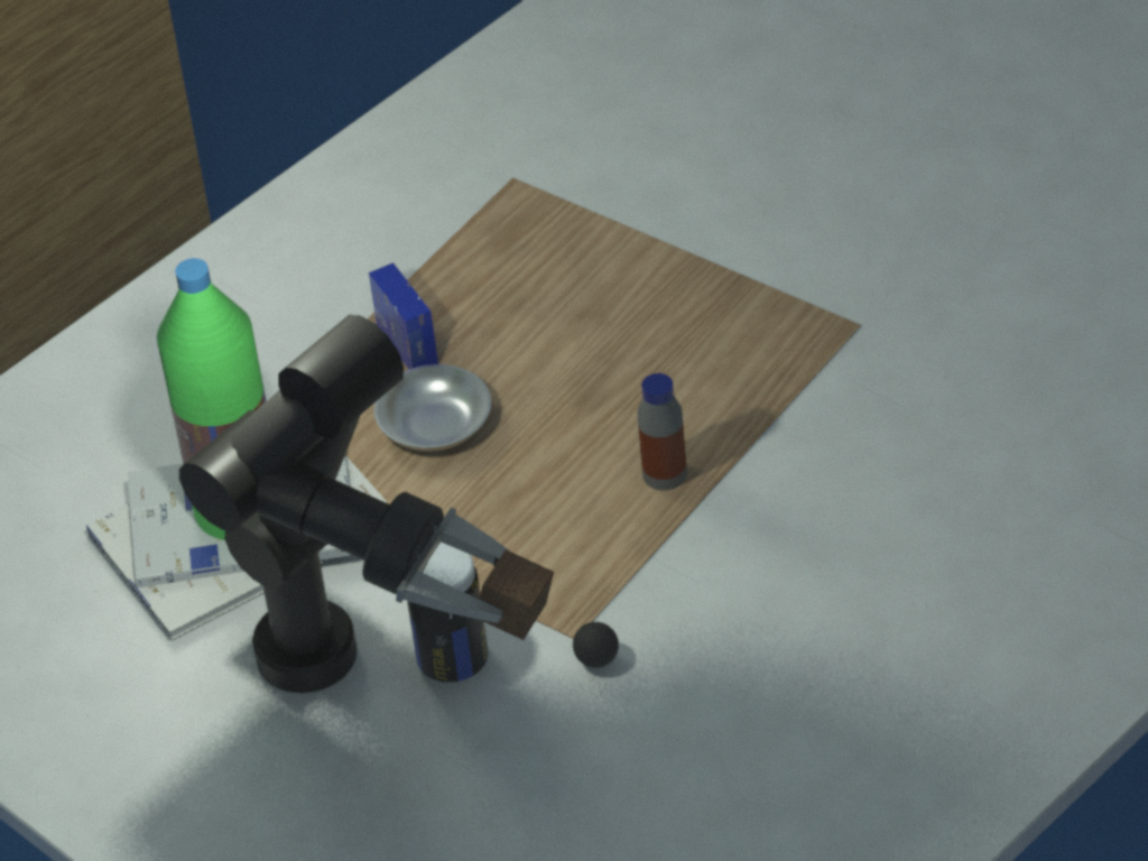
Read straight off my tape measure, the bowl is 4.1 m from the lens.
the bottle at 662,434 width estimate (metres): 0.05
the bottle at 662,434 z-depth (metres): 3.93
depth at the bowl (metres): 4.1
